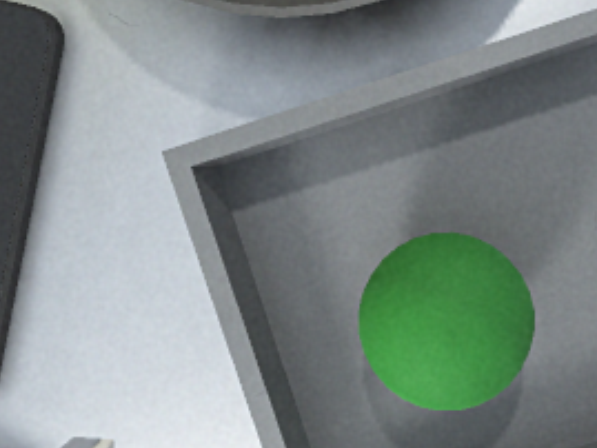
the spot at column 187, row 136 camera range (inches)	10
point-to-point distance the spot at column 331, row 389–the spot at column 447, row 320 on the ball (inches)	3
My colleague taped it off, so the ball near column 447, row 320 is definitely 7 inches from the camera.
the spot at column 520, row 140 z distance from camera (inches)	9
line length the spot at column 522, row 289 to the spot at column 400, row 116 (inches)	3
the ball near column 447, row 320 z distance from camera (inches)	7
